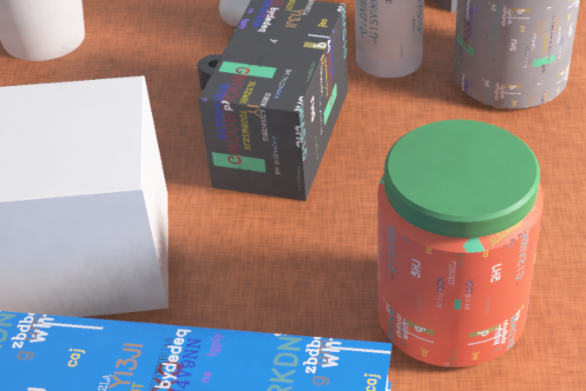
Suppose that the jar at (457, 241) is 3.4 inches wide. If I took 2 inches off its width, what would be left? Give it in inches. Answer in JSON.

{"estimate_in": 1.4}

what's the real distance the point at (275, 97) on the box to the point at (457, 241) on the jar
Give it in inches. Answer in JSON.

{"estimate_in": 7.6}

